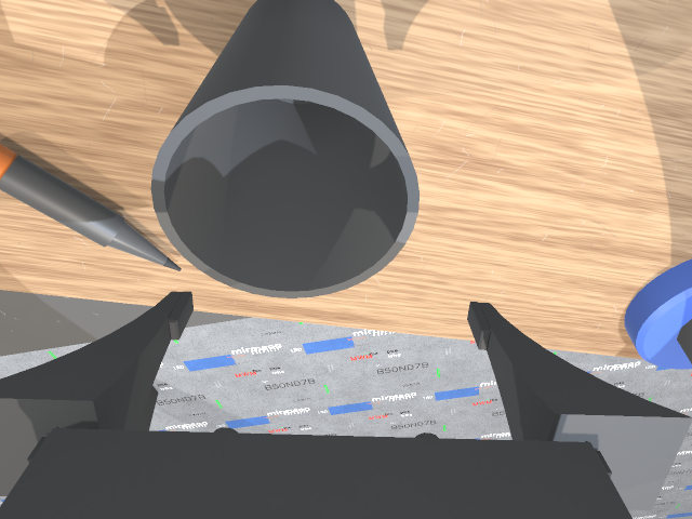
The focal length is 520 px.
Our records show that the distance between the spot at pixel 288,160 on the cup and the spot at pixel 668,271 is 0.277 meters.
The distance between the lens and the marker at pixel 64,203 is 0.273 meters.
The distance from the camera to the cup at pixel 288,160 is 0.224 meters.
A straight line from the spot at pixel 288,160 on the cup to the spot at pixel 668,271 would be 0.277 meters long.
